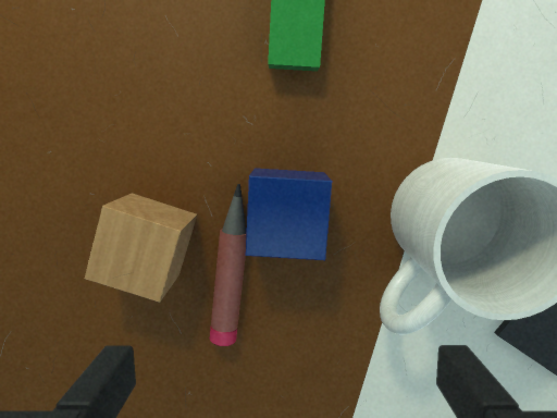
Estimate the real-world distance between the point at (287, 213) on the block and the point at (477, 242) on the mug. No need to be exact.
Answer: Approx. 0.13 meters
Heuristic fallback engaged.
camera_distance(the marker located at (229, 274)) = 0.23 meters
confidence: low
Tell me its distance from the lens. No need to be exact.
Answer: Approx. 0.25 meters
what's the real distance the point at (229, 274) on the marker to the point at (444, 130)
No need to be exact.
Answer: Approx. 0.16 meters
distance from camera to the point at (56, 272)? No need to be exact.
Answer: Approx. 0.27 meters
